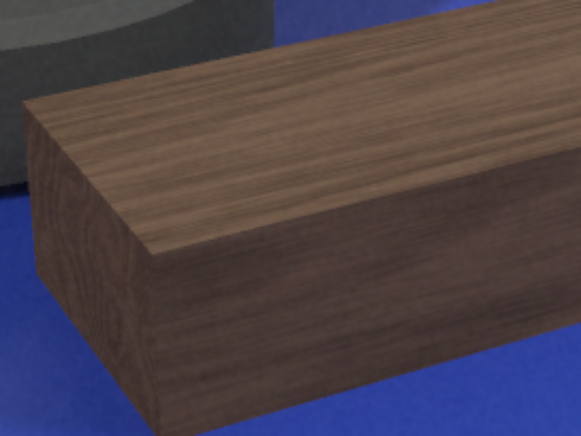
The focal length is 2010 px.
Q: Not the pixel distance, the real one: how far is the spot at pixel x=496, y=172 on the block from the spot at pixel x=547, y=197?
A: 0.012 m
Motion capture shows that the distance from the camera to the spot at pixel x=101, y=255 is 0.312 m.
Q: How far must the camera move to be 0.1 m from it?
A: 0.212 m
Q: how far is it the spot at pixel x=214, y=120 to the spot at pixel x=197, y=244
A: 0.04 m
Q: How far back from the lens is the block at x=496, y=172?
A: 0.311 m
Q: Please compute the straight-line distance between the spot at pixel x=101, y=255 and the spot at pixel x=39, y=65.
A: 0.062 m
